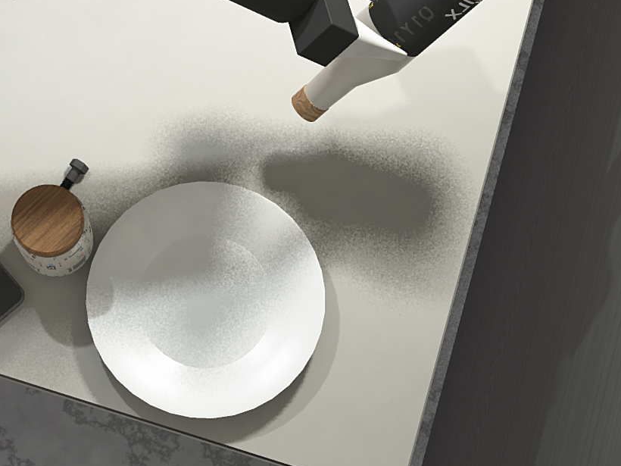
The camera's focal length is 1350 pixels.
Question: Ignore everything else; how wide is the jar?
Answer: 6.5 cm

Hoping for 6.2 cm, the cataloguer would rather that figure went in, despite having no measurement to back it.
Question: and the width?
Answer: 6.5 cm

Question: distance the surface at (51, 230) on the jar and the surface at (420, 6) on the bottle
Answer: 35.8 cm

